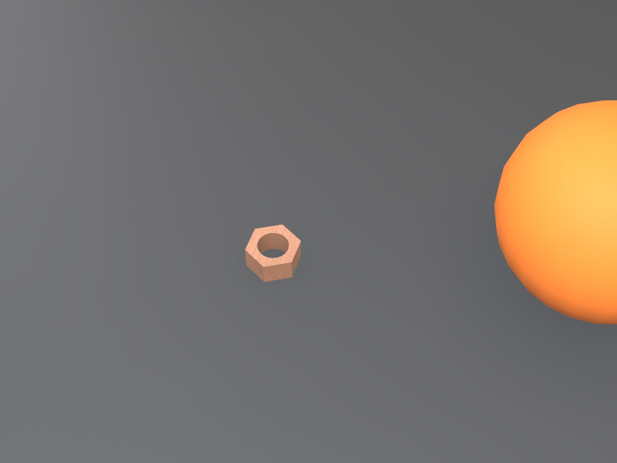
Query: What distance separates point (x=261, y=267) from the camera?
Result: ~372 mm.
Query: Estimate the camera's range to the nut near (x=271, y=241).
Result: ~385 mm.
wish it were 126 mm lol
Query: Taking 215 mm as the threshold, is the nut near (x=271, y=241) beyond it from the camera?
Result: Yes.
